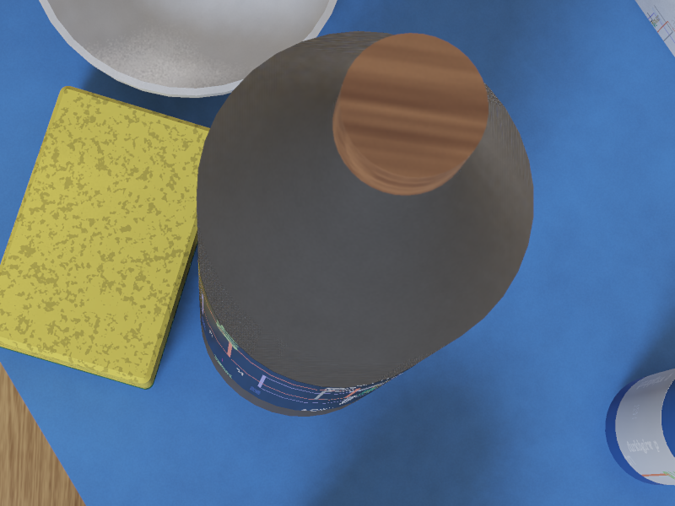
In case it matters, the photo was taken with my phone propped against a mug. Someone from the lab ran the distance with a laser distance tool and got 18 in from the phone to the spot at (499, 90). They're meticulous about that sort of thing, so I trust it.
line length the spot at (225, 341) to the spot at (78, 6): 6.1 in
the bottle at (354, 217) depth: 8.7 in
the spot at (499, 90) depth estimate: 18 in
